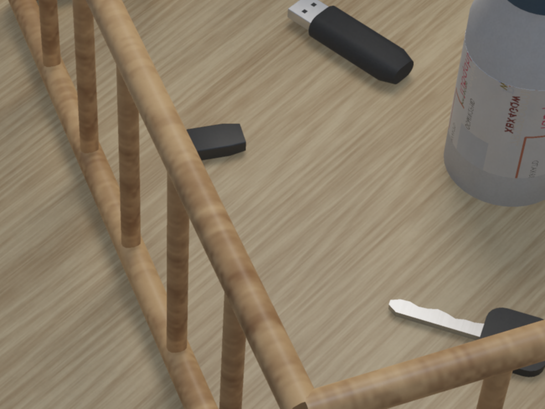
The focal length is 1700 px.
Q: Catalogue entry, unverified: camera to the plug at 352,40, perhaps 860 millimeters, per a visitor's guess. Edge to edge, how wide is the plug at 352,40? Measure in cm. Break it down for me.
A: Depth: about 63.5 cm
Edges: (339, 55), (361, 22)
Size in pixels = sqrt((361 - 339)^2 + (55 - 22)^2) = 40 px
Real size = depth * size in pixels / focal length = 63.5 * 40 / 1700 = 1.5 cm
